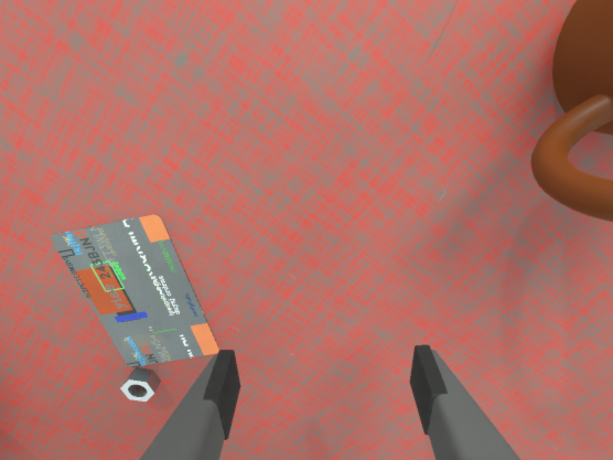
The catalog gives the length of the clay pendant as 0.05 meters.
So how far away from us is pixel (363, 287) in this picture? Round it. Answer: 0.17 meters
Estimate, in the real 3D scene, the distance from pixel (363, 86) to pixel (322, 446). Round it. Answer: 0.22 meters
